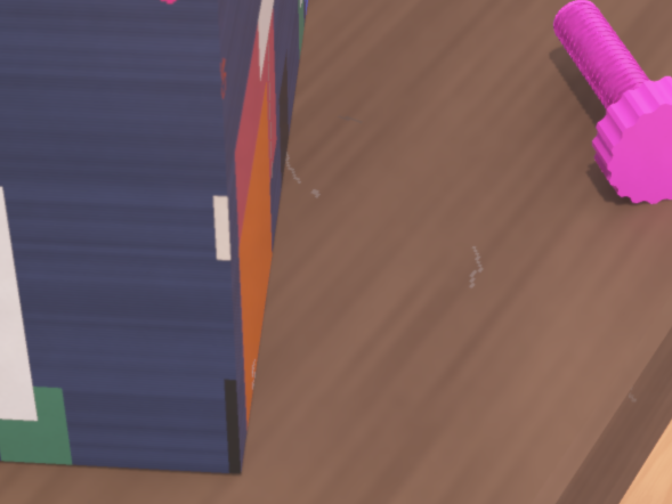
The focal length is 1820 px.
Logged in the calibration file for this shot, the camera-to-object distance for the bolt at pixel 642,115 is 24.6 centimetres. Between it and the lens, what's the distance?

I'll go with the given 24.6 centimetres.

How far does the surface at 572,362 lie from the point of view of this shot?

The camera is 23.5 centimetres from the surface at 572,362.

